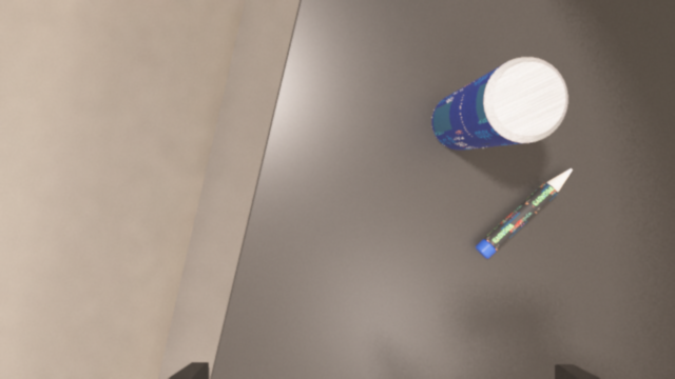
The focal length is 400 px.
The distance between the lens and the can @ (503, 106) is 24.6 cm.
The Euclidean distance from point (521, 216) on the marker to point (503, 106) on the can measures 16.2 cm.
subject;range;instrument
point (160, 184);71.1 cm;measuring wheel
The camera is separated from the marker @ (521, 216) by 35.1 cm.
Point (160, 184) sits 71.1 cm from the camera.
